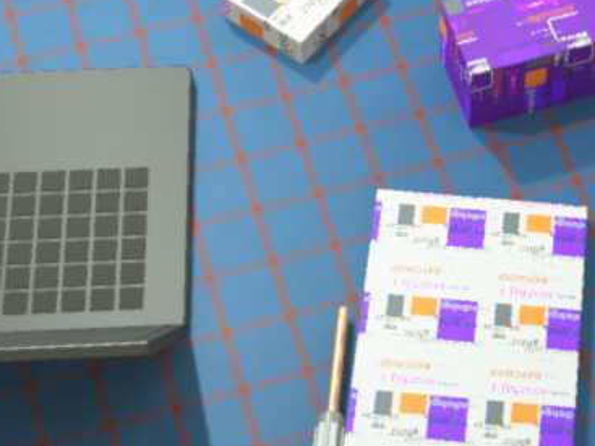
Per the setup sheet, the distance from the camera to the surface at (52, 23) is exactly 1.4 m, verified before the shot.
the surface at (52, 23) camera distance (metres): 1.4
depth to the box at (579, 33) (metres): 1.283
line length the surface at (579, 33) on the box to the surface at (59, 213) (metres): 0.392
